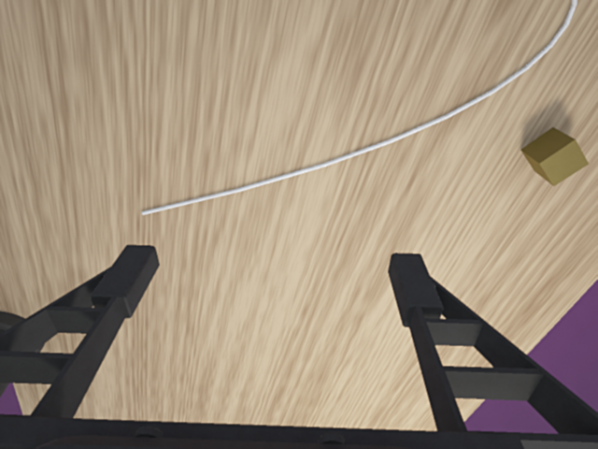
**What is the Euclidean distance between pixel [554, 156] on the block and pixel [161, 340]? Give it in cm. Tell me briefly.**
They're about 51.5 centimetres apart.

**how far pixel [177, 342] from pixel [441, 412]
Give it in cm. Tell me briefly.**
Roughly 49.1 centimetres.

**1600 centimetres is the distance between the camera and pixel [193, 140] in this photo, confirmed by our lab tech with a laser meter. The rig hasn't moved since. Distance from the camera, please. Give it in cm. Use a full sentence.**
It looks closer to 35 centimetres, so I'd double-check that 1600 centimetres.

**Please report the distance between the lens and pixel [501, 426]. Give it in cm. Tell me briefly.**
Somewhere near 223.4 centimetres.

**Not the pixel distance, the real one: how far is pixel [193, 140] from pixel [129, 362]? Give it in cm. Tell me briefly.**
Looks like 37.2 centimetres.

